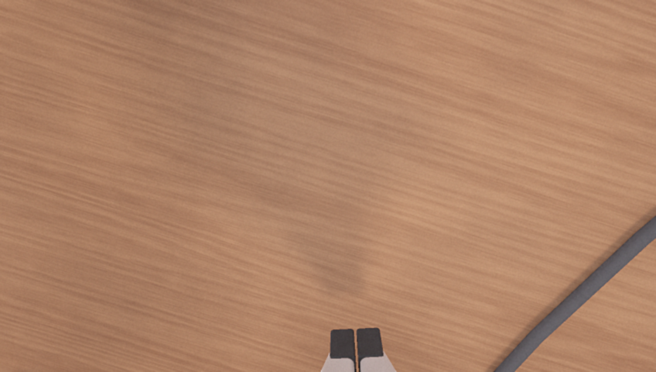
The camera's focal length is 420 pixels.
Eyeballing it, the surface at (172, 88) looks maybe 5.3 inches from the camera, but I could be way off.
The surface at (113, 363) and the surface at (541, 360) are 7 inches apart.
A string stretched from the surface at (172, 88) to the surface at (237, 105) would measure 0.9 inches.
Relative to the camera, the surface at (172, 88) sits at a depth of 5.8 inches.
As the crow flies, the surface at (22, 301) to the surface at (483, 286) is 7.4 inches.
